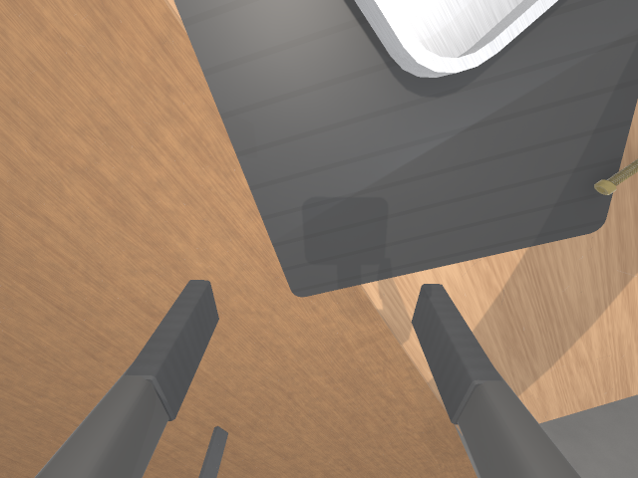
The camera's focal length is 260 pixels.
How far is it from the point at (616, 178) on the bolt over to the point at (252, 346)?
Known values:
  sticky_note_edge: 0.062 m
1.651 m.
